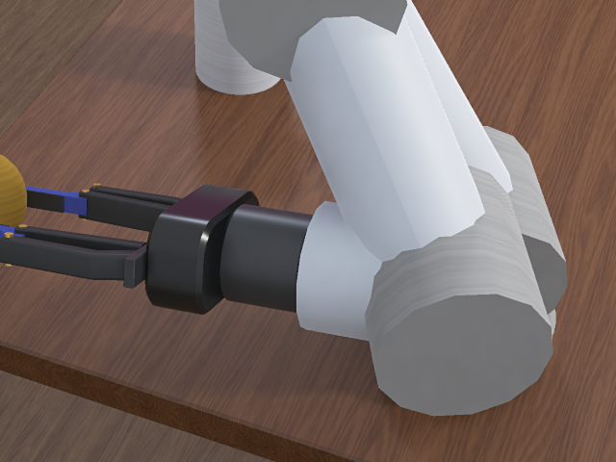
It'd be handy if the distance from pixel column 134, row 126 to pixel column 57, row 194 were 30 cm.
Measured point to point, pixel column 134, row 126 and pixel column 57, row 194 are 26 cm apart.
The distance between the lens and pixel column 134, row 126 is 104 cm.
